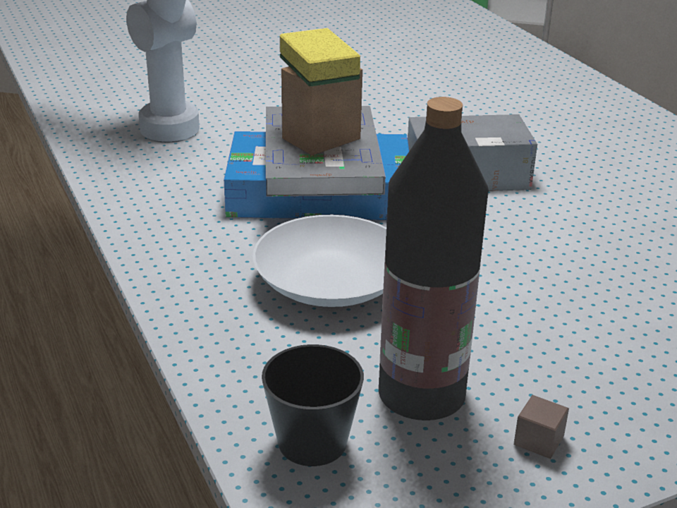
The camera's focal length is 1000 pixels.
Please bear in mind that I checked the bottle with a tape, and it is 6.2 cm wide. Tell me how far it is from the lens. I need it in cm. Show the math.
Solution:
Physical size ≈ 6.2 cm (as stated)
Edge pixels: (385, 253), (480, 263)
Size in pixels = √((480 - 385)² + (263 - 253)²) = 96 px
Distance from the camera = focal length × physical size / size in pixels = 1000 × 6.2 / 96 = 64.6 cm
